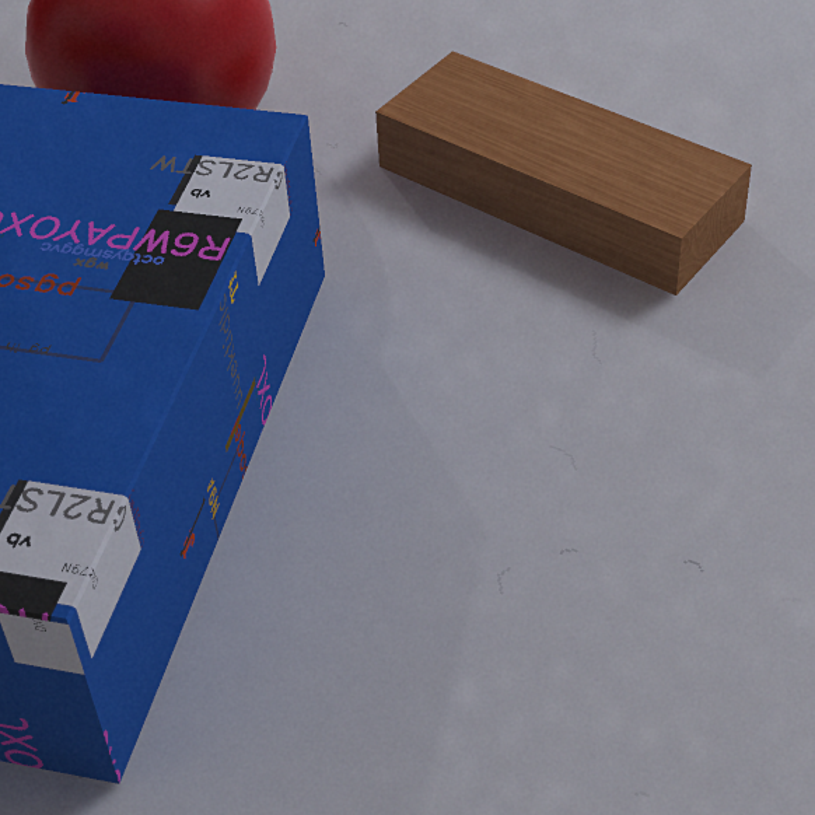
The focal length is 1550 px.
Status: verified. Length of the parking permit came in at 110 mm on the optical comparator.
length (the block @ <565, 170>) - 117 mm
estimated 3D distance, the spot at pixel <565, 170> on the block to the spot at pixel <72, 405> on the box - 183 mm
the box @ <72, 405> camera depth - 352 mm
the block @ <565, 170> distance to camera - 472 mm
